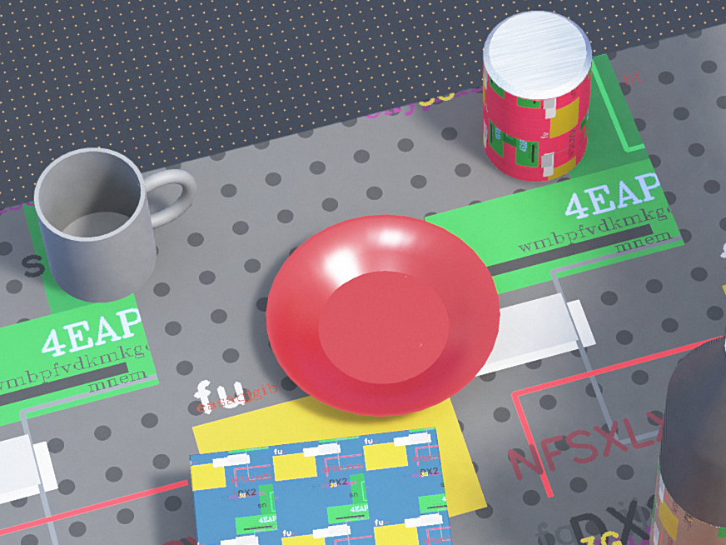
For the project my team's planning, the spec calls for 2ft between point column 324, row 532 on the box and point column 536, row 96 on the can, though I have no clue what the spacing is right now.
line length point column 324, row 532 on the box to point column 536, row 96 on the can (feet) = 1
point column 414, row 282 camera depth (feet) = 6
